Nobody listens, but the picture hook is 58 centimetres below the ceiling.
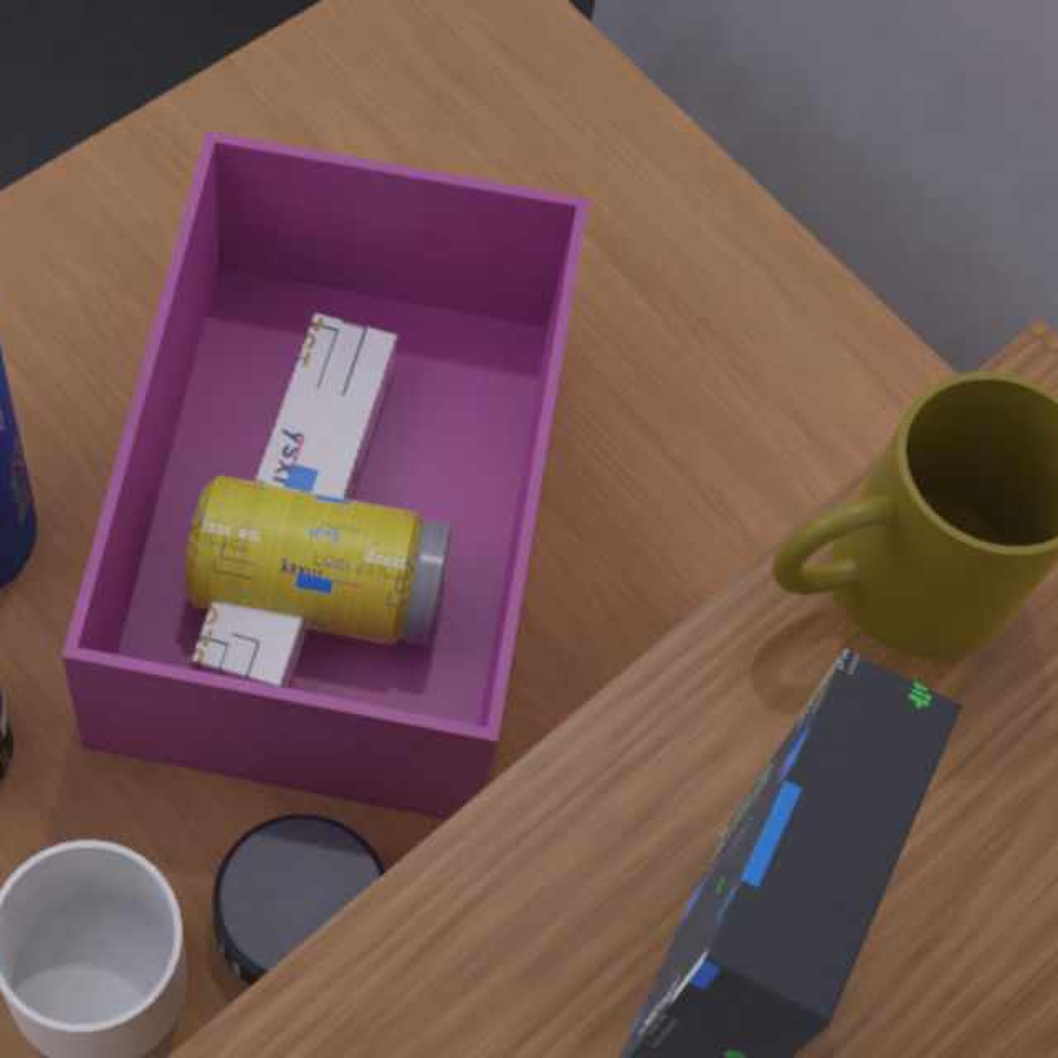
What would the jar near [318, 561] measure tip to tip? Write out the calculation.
Distance ≈ 100.8 cm
Endpoints: (191, 538), (442, 586)
Span in pixels = √((442 - 191)² + (586 - 538)²) = 256 px
Focal length ≈ 2040 px
Physical span = distance × span in pixels / focal length = 100.8 × 256 / 2040 = 12.6 cm
